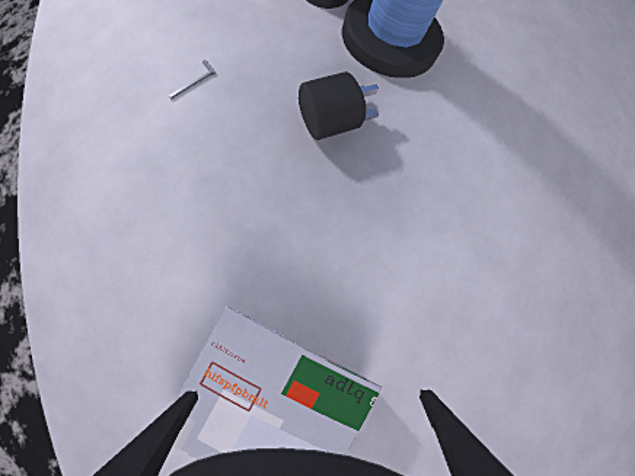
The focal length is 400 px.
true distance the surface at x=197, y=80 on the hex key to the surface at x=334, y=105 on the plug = 117 millimeters.
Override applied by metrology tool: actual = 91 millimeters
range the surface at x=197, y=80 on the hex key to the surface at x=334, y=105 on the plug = 91 millimeters.
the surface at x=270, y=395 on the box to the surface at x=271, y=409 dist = 7 millimeters.
